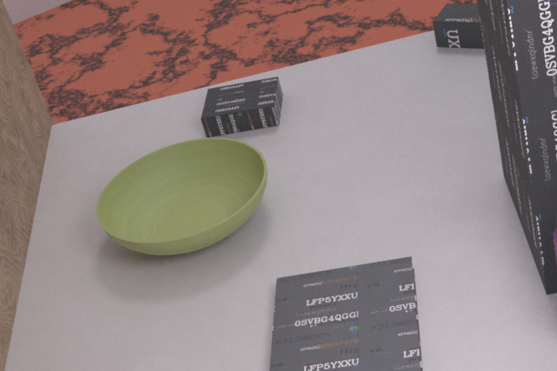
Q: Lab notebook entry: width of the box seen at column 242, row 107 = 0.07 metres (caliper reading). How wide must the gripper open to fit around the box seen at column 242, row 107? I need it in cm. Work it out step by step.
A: Real span = 7.0 cm (given)
There's nothing to calculate: the width is 7.0 cm.
